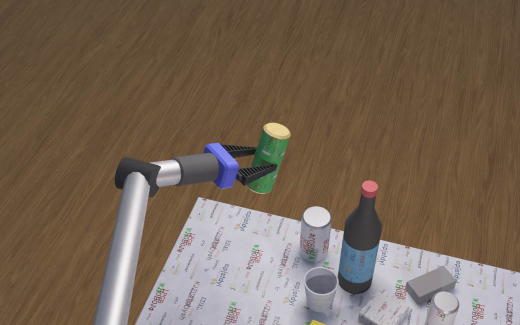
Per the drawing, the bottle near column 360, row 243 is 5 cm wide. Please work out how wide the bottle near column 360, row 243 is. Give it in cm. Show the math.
Real size ≈ 5.0 cm (your figure)
No estimate is needed, so the answer is 5.0 cm.
